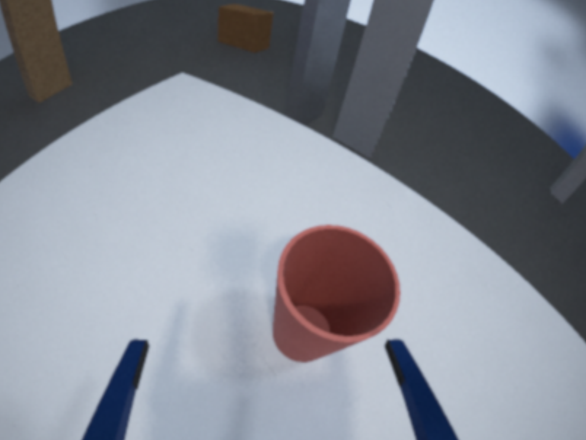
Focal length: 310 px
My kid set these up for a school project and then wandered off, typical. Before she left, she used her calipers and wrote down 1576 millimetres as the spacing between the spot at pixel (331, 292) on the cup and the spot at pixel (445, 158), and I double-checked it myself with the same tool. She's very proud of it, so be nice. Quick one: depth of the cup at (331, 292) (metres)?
0.181
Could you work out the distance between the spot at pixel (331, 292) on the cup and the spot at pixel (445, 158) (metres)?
1.576
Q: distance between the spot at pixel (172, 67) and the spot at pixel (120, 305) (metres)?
1.84
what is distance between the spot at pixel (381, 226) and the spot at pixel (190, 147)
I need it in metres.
0.191
